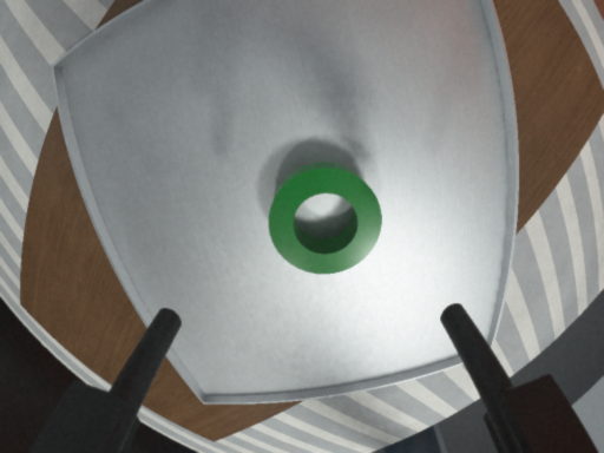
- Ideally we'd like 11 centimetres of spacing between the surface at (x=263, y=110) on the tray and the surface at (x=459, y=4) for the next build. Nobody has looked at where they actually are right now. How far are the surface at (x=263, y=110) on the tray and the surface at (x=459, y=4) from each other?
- About 13.2 centimetres
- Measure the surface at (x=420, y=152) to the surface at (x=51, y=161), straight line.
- About 25.3 centimetres
